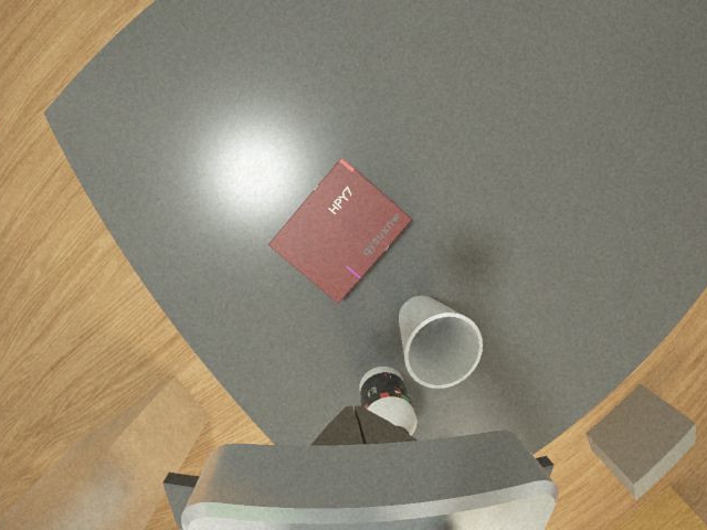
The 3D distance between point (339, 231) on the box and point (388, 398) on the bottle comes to 0.164 metres.
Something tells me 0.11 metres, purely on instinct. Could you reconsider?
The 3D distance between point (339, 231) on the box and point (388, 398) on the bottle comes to 0.164 metres.
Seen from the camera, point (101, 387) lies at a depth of 1.248 metres.
